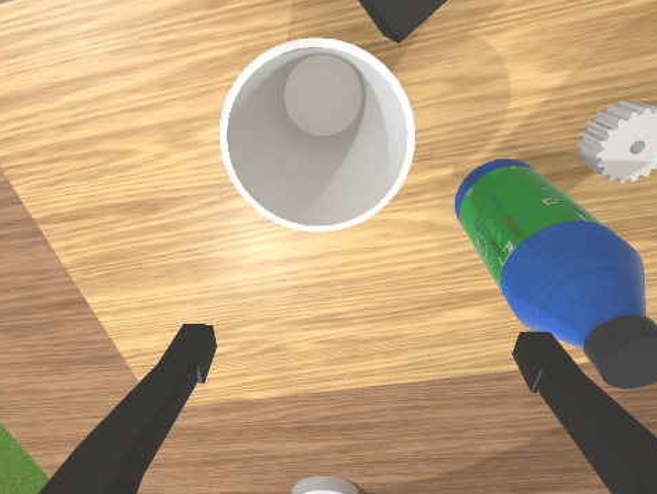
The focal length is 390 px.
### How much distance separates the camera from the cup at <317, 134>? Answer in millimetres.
271

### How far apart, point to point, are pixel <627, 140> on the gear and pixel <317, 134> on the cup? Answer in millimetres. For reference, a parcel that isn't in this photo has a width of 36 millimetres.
200

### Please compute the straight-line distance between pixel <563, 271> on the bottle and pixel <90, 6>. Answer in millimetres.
307

